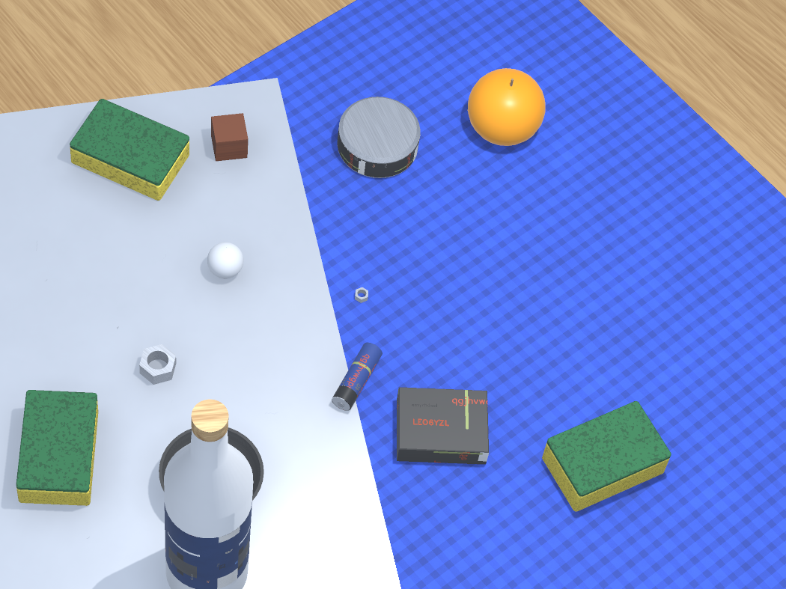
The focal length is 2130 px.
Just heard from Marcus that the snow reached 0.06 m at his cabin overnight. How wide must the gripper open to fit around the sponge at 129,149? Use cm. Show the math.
Distance ≈ 218.6 cm
Opposite edges: (115, 181), (143, 116)
Span in pixels = √((143 - 115)² + (181 - 116)²) = 71 px
Physical span = distance · span in pixels / focal length = 218.6 · 71 / 2130 = 7.3 cm
